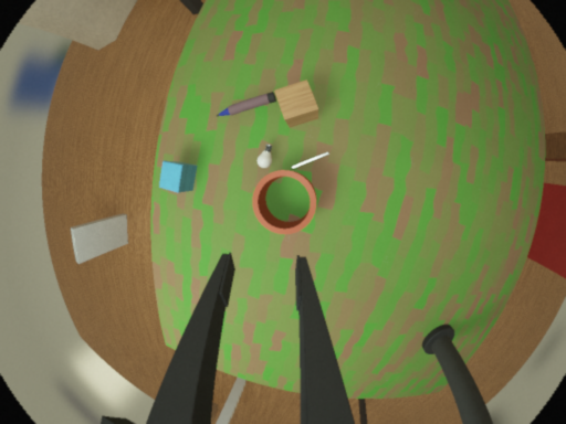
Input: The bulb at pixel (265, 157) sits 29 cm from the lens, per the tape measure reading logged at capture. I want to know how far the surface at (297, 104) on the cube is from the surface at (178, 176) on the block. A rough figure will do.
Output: 21 cm
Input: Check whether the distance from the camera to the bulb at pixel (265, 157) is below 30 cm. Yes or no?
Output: Yes
